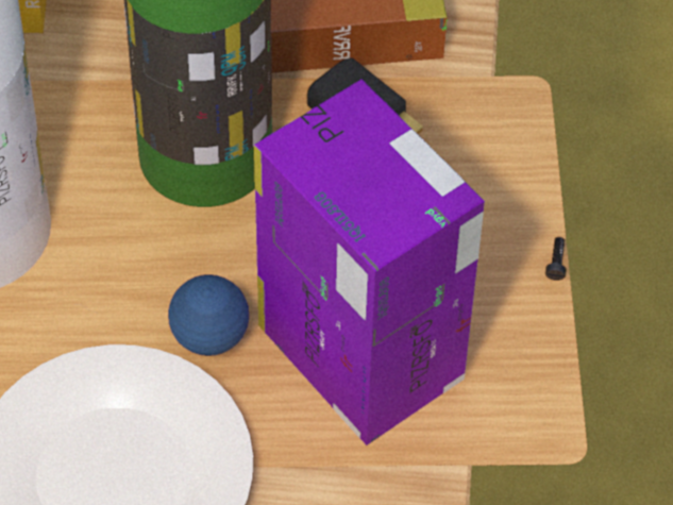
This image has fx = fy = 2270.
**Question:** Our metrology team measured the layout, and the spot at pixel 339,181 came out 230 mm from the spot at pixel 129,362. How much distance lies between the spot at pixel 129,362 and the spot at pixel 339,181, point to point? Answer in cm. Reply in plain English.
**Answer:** Straight-line distance, the spot at pixel 129,362 to the spot at pixel 339,181: 23 centimeters.

